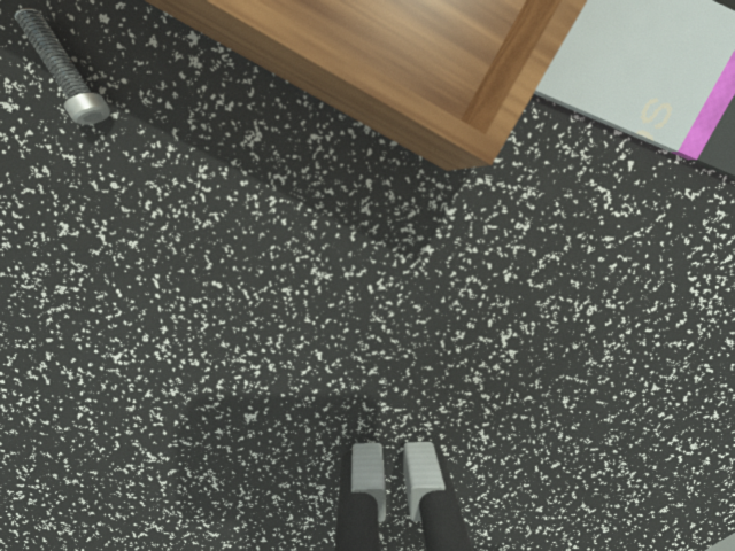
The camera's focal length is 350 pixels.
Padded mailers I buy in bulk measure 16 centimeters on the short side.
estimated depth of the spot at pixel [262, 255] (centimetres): 11
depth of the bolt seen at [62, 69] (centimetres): 9
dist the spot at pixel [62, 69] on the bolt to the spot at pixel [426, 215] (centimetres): 10
